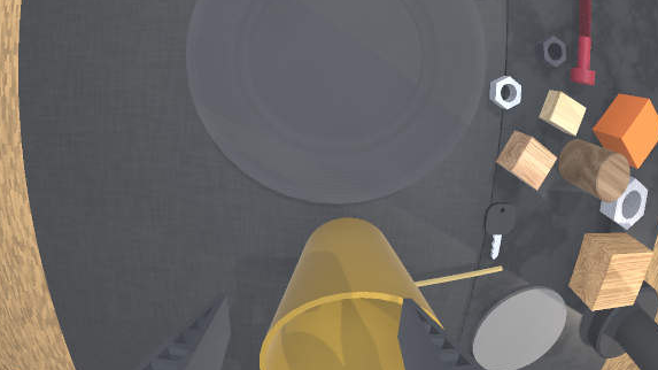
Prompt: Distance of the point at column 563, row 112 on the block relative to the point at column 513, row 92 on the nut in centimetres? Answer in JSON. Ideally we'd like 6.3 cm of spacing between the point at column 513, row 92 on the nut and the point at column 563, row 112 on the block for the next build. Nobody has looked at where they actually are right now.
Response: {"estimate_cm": 3.9}

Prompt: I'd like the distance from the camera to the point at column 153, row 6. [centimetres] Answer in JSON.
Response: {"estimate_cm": 21.4}

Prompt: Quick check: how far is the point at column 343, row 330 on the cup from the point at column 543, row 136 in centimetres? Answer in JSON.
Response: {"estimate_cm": 19.8}

